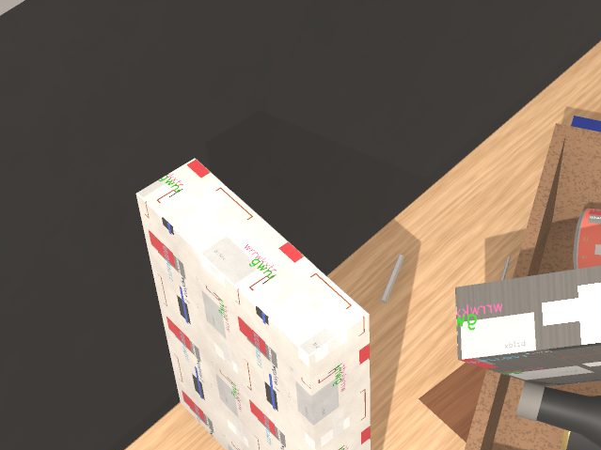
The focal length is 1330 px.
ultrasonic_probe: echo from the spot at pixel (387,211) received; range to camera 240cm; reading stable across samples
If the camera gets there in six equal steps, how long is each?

40cm

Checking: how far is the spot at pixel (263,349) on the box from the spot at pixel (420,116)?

109.1cm

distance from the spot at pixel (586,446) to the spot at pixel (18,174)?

74cm

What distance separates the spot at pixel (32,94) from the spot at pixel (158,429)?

42cm

